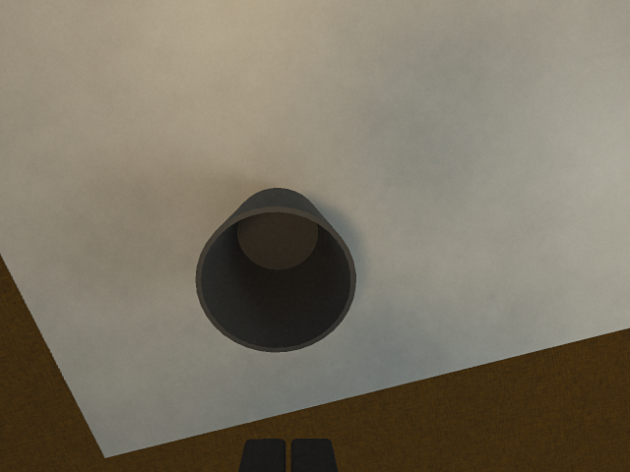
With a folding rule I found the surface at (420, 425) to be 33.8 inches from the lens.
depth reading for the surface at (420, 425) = 33.8 inches
